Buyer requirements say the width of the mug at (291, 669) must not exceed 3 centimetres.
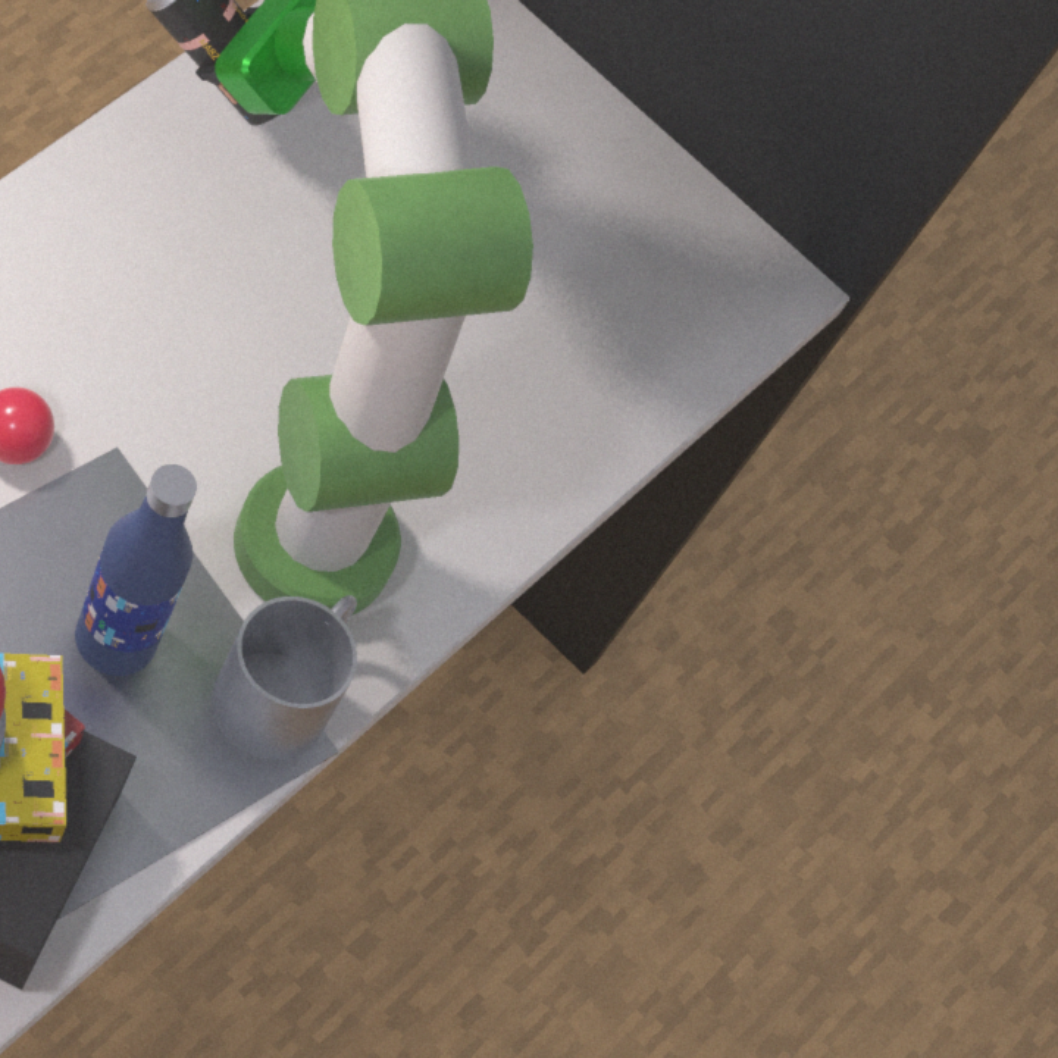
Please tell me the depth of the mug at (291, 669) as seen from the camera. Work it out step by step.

Physical size ≈ 8.5 cm
Edge pixels: (234, 642), (341, 695)
Size in pixels = √((341 - 234)² + (695 - 642)²) = 119 px
Focal length ≈ 2720 px
Depth = focal length × physical size / size in pixels = 2720 × 8.5 / 119 = 194.3 cm
